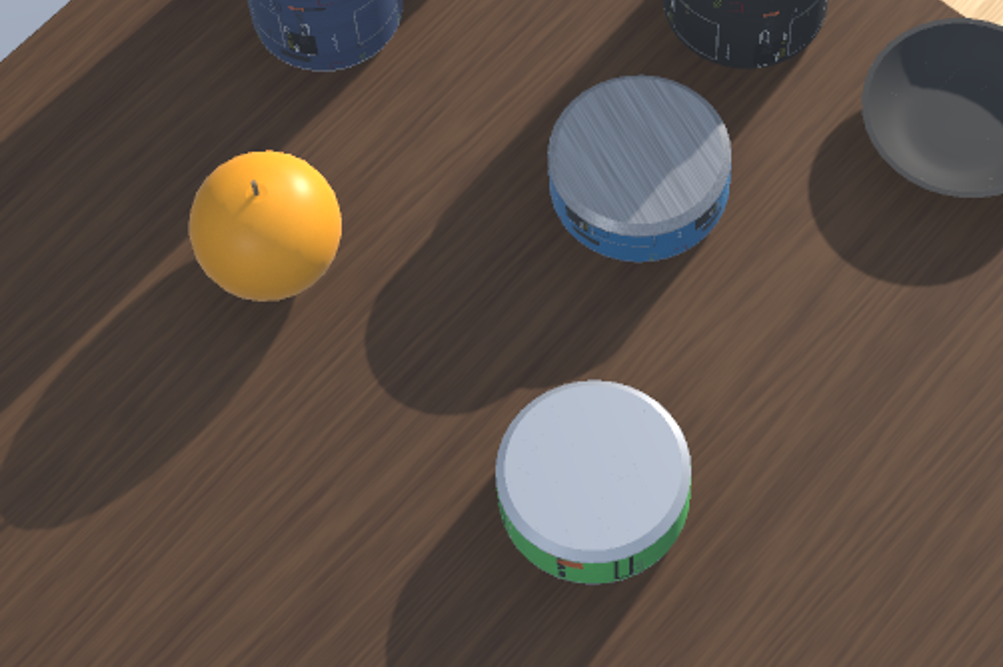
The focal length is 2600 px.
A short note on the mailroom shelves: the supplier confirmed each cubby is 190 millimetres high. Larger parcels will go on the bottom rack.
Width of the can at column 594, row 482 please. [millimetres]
approx. 84 millimetres
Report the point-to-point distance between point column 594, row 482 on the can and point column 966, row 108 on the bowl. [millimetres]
approx. 271 millimetres
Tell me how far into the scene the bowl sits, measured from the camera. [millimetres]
approx. 1247 millimetres
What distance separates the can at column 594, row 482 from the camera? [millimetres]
approx. 1123 millimetres
